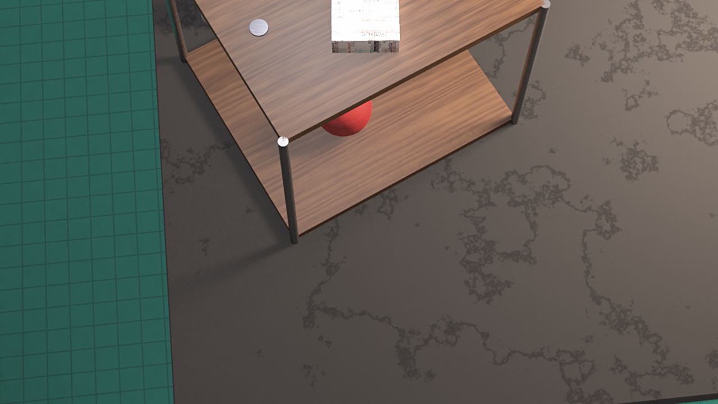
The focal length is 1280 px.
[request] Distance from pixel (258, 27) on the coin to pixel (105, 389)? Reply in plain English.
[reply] The 3D distance between pixel (258, 27) on the coin and pixel (105, 389) comes to 1.26 m.
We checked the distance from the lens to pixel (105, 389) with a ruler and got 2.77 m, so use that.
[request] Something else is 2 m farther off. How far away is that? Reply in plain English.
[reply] Going by the figure you gave, it's 4.77 m.
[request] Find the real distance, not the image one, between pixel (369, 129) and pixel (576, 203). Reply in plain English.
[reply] Going straight from pixel (369, 129) to pixel (576, 203) covers 0.32 m.
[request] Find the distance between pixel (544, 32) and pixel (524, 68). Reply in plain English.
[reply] The segment joining pixel (544, 32) and pixel (524, 68) has a length of 0.24 m.
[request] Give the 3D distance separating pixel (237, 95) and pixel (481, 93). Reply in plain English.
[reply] The Euclidean distance from pixel (237, 95) to pixel (481, 93) measures 0.37 m.
